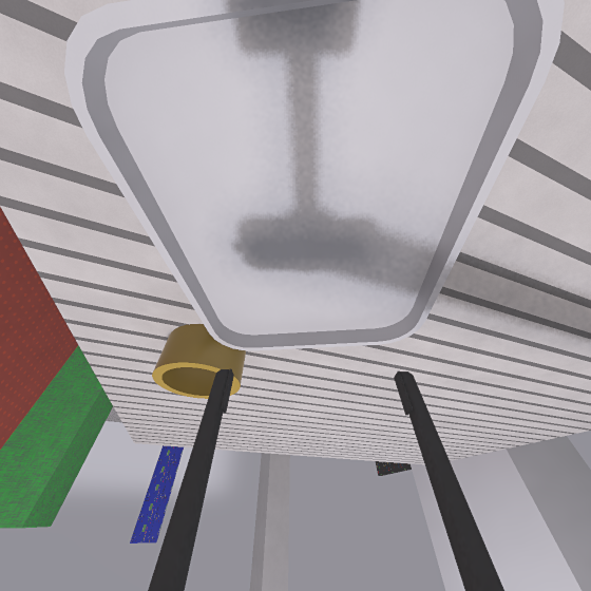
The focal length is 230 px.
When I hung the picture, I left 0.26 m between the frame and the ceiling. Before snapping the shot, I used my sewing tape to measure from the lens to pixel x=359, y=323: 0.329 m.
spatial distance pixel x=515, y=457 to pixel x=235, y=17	1.852 m.
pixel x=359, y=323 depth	0.329 m.
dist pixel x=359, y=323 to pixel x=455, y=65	0.259 m.
